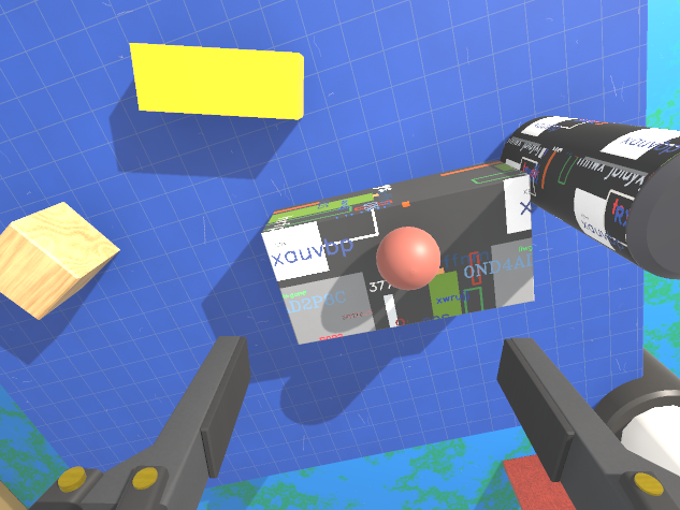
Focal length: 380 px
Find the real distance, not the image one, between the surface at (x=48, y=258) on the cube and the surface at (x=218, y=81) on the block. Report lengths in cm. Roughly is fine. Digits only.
15

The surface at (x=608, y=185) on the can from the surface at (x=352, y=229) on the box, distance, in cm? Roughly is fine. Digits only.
12

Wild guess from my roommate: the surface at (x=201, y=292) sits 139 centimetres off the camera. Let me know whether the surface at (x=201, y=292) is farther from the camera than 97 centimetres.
no

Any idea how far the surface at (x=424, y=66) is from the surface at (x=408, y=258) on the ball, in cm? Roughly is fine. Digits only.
13

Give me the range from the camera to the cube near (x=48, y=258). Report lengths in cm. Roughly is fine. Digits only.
24

